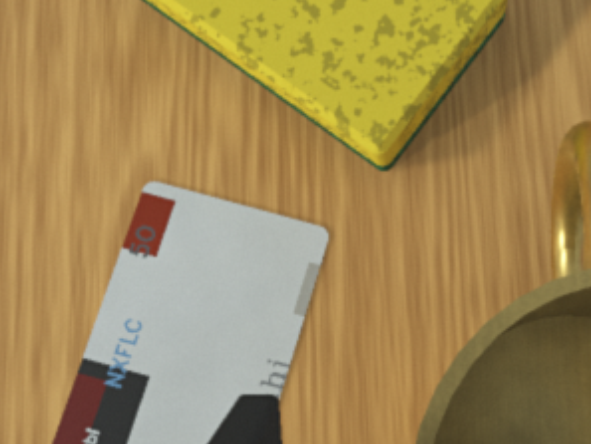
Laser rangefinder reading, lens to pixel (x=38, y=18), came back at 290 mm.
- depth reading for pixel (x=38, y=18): 290 mm
